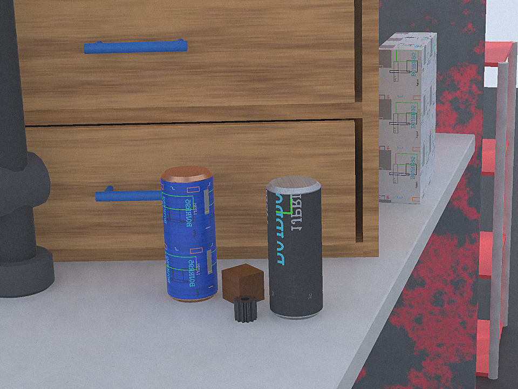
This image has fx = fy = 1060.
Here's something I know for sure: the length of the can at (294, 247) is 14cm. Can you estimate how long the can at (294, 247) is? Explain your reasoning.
Real span ≈ 14.0 cm, as given
Answer: 14.0 cm
